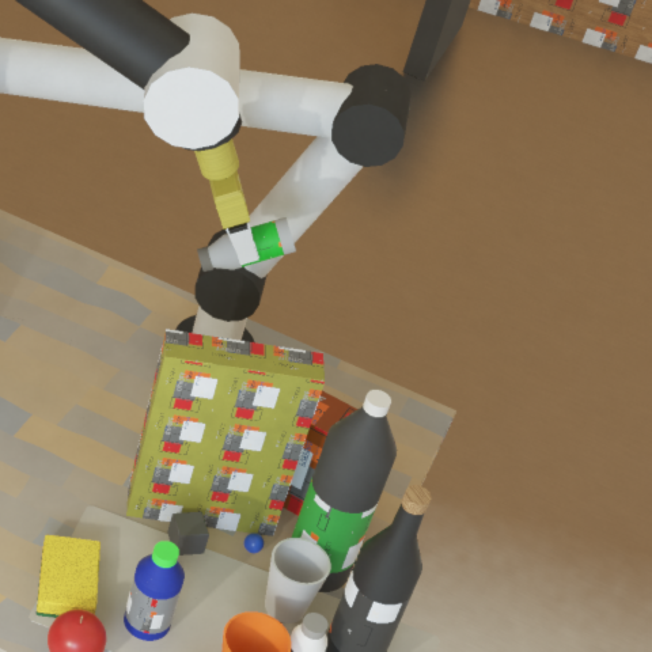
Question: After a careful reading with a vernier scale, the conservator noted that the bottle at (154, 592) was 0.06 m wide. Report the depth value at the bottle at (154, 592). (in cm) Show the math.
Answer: Real span ~ 6.0 cm (your figure)
Opposite edges: (131, 584), (179, 596)
Span in pixels = sqrt((179 - 131)**2 + (596 - 584)**2) = 49 px
Focal length ~ 1590 px
Distance from the camera = focal length * real span / span in pixels = 1590 * 6.0 / 49 = 194.7 cm
